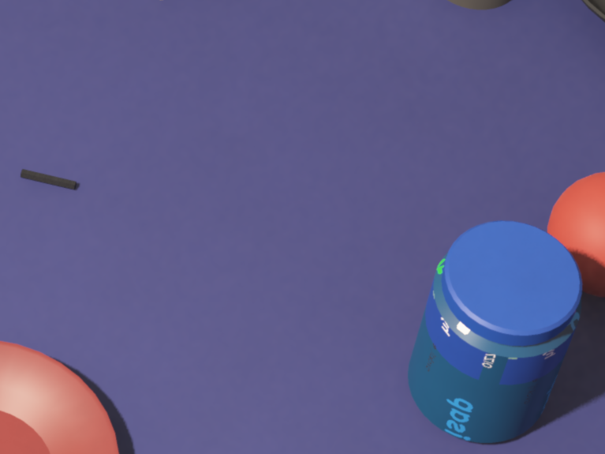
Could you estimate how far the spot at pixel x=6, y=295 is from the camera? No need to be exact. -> 1.4 m
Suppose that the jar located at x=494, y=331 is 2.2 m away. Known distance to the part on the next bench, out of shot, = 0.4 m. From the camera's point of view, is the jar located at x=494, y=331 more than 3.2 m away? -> Nope
